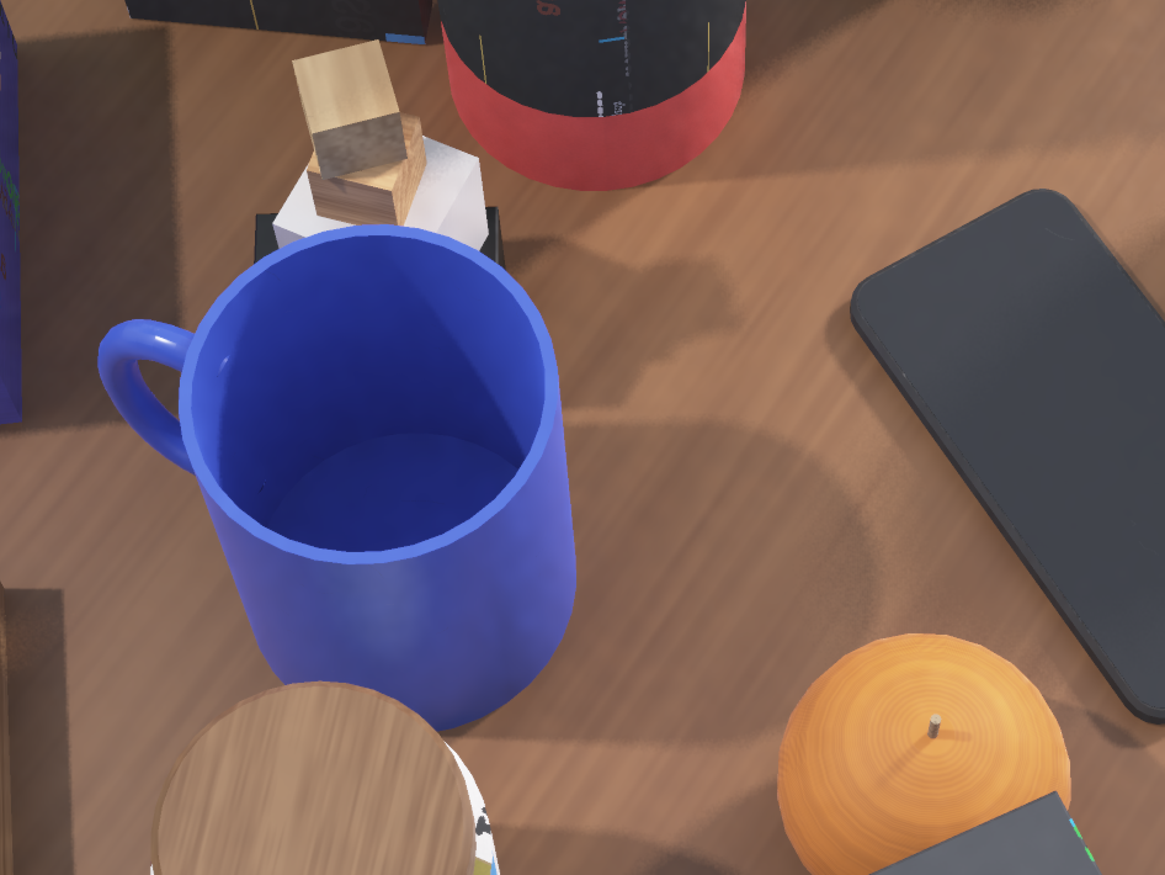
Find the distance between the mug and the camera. Approximately 79.1 centimeters.
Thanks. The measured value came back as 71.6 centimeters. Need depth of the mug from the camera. No need to estimate: it's 71.6 centimeters.
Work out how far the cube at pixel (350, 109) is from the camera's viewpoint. Depth: 63.6 centimeters.
